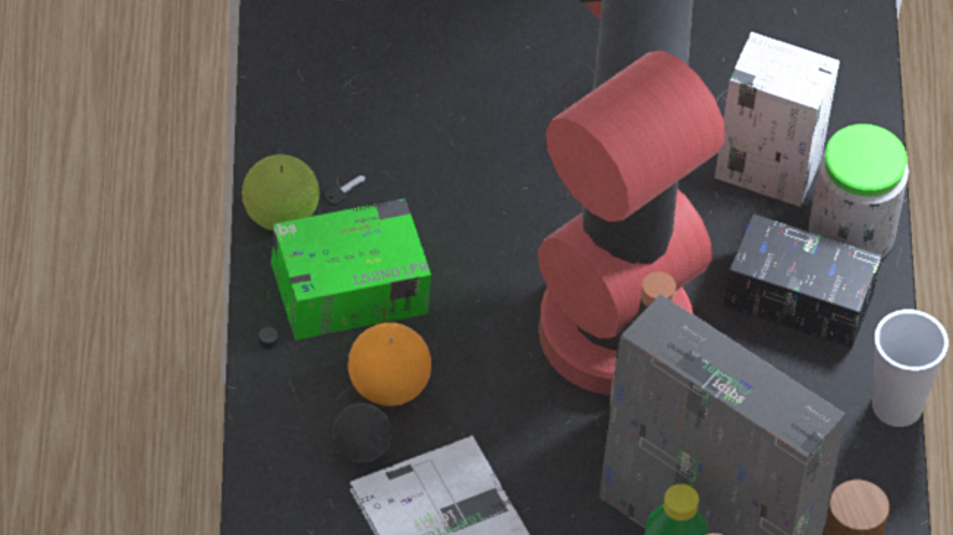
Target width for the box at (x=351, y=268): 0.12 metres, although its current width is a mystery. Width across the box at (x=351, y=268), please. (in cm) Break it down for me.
Depth: about 474.5 cm
Edges: (277, 283), (422, 254)
Size in pixels = sqrt((422 - 277)^2 + (283 - 254)^2) = 148 px
Focal length: about 5040 px
Real size = depth * size in pixels / focal length = 474.5 * 148 / 5040 = 13.9 cm
